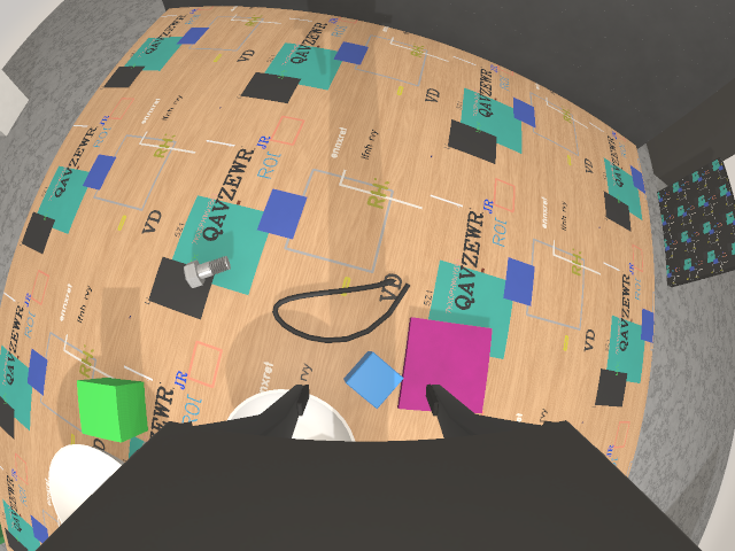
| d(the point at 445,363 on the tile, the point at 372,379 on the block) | 9 centimetres |
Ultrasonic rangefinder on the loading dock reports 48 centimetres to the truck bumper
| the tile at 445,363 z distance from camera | 33 centimetres |
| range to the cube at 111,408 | 22 centimetres |
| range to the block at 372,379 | 28 centimetres |
